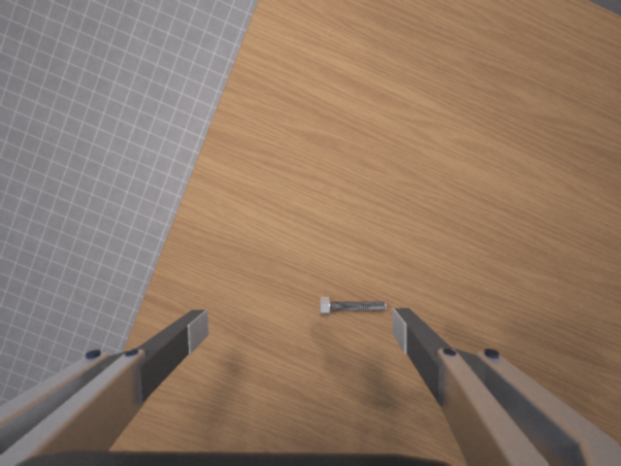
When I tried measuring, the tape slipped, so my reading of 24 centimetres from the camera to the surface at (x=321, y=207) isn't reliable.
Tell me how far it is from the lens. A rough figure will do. 28 centimetres, roughly.
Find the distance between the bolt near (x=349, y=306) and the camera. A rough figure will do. Roughly 28 centimetres.
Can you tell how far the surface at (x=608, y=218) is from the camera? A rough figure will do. 29 centimetres from the camera.
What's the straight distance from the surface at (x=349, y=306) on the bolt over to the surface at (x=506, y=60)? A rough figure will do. That's roughly 30 centimetres.
